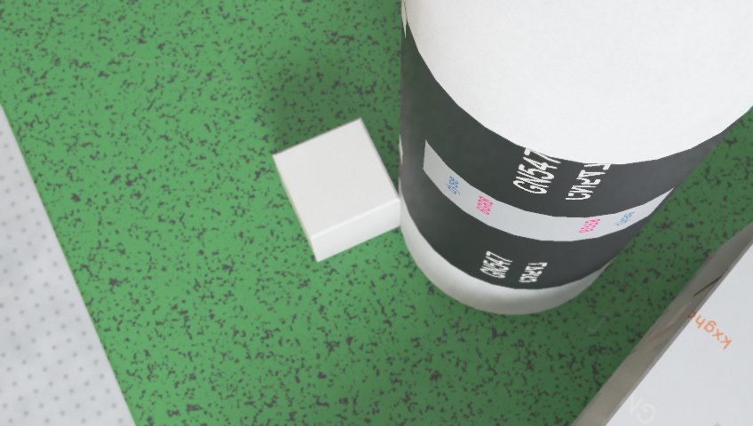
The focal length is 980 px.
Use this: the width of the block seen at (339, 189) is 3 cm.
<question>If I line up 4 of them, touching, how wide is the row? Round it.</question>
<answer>12 cm</answer>
